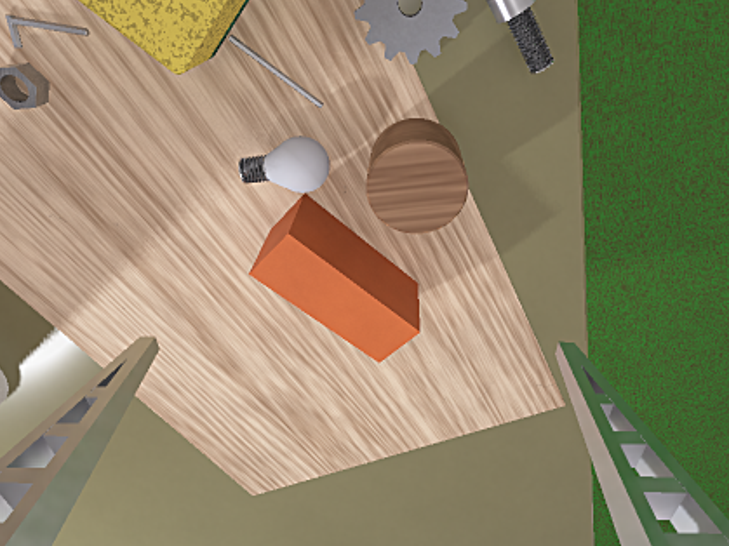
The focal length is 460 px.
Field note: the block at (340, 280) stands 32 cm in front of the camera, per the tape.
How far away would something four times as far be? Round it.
128 cm
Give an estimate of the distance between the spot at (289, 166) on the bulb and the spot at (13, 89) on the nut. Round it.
approximately 19 cm
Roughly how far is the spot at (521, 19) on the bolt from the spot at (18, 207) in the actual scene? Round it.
approximately 39 cm
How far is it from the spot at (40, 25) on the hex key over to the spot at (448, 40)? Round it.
approximately 25 cm
